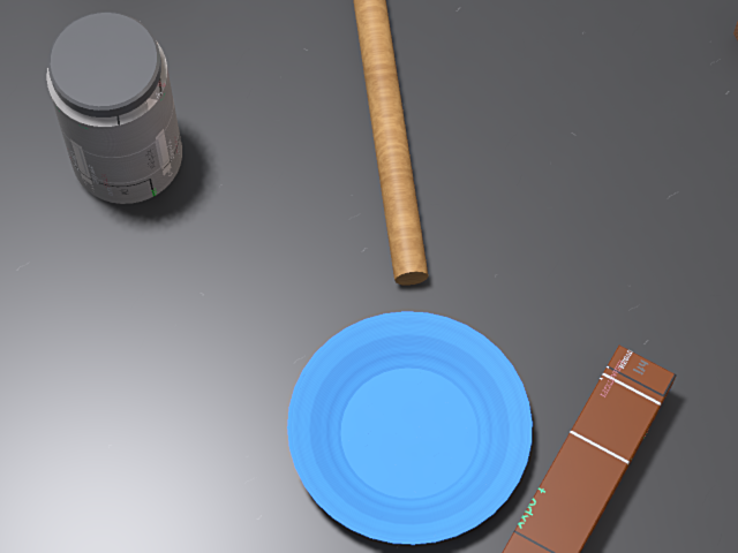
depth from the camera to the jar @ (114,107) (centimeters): 136
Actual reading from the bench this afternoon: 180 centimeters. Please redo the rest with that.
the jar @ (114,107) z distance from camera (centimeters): 180
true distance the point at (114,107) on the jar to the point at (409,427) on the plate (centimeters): 41
